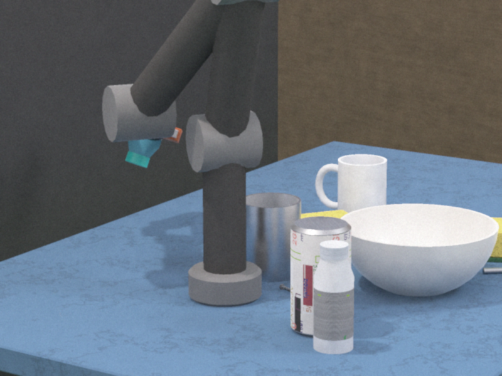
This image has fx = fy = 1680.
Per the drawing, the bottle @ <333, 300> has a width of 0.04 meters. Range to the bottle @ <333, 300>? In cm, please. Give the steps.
Physical size = 4.0 cm (as stated)
Opposite edges: (314, 297), (353, 297)
Apparent size = 353 - 314 = 39 px
Distance = focal length · physical size / apparent size = 1680 · 4.0 / 39 = 172.3 cm
